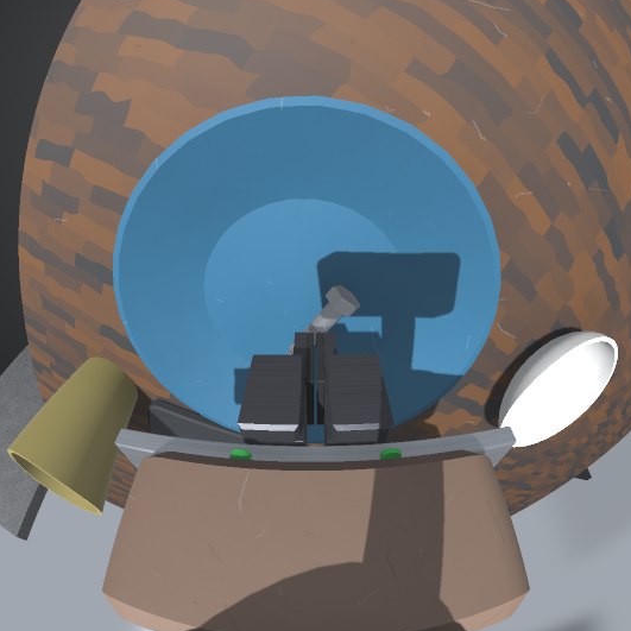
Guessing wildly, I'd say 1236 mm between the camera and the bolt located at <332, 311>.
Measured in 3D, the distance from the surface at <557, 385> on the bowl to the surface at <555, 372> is 18 mm.
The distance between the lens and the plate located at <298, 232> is 106 mm.
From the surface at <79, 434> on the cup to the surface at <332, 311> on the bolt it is 144 mm.
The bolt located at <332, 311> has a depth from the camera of 114 mm.
